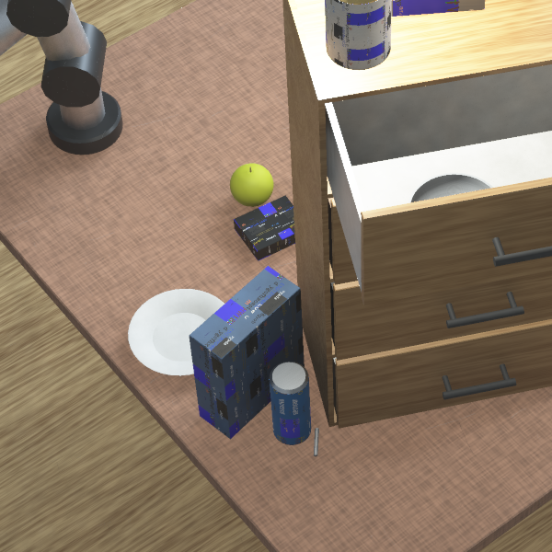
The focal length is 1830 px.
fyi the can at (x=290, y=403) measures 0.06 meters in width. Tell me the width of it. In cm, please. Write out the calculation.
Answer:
True size = 6.0 cm (from the question)
Answer: 6.0 cm
